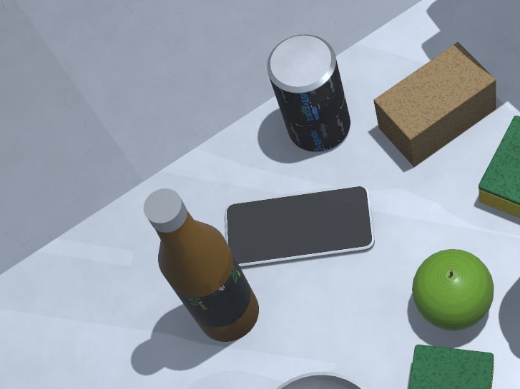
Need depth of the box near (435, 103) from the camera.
The range from the camera to the box near (435, 103) is 1.044 meters.
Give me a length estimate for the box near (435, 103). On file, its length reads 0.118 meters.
The overall length of the box near (435, 103) works out to 0.118 meters.
